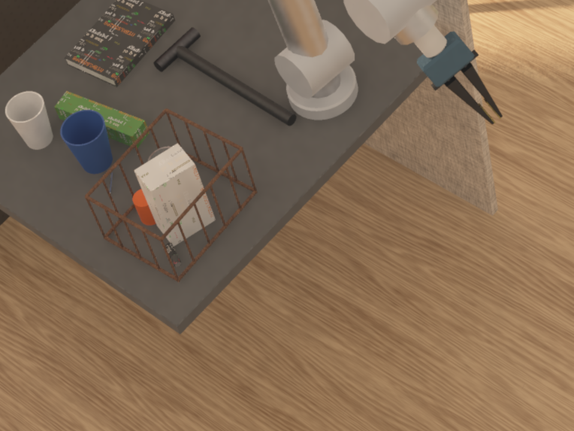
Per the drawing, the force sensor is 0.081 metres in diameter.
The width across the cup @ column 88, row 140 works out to 0.08 metres.
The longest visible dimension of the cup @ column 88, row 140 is 0.12 metres.
